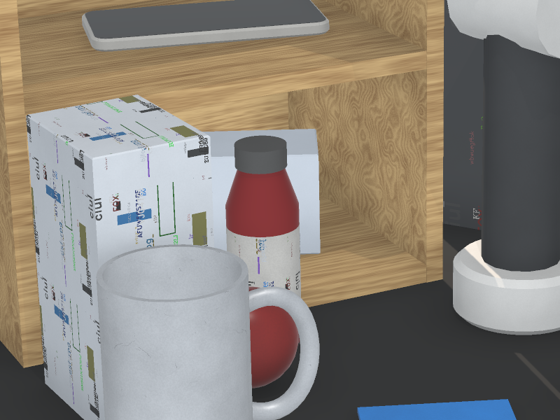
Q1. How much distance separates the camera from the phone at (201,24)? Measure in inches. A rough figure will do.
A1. The distance between the lens and the phone at (201,24) is 49 in.

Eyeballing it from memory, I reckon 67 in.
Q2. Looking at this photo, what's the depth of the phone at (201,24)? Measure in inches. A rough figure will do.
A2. Along the camera's viewing axis, the phone at (201,24) is 49 in out.

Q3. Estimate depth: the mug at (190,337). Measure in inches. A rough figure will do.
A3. The range from the camera to the mug at (190,337) is 38 in.

